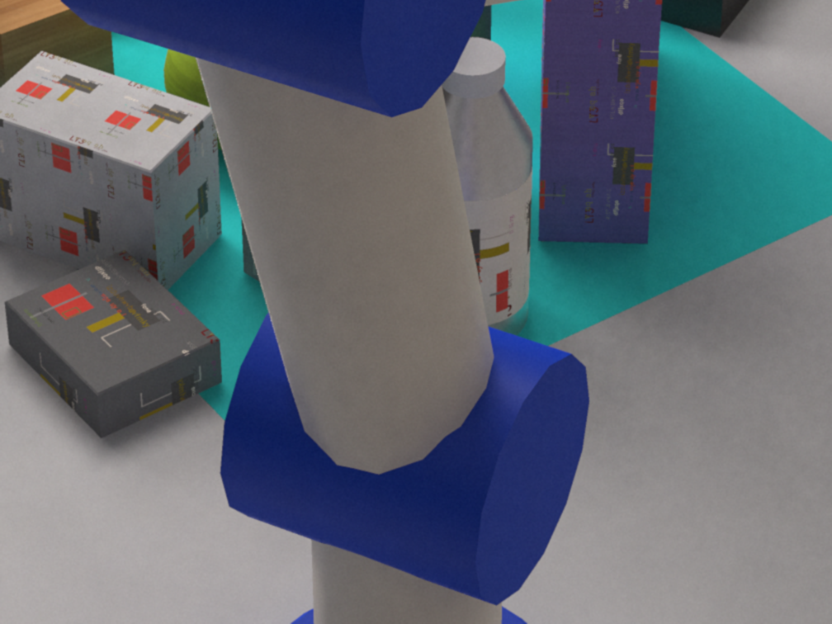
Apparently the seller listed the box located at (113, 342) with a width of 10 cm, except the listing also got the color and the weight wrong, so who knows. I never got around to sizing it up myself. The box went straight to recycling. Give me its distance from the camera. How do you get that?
Physical size ≈ 7.6 cm
Opposite edges: (39, 376), (186, 308)
Size in pixels = sqrt((186 - 39)^2 + (376 - 308)^2) = 162 px
Focal length ≈ 3190 px
Distance = focal length * physical size / size in pixels = 3190 * 7.6 / 162 = 149.7 cm
